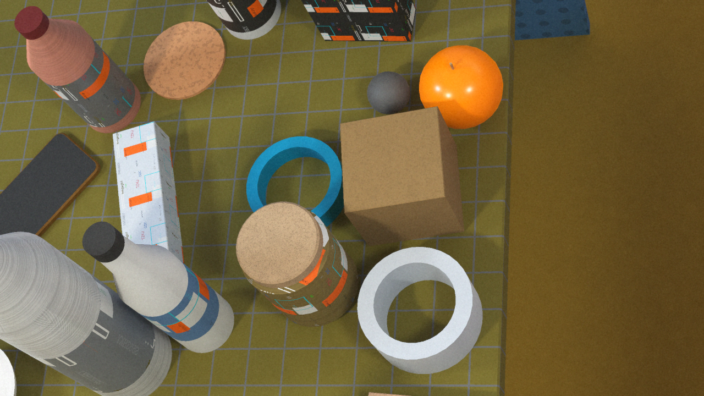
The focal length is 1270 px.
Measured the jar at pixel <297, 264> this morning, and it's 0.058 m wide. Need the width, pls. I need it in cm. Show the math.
Real span = 5.8 cm (given)
So the width is 5.8 cm.
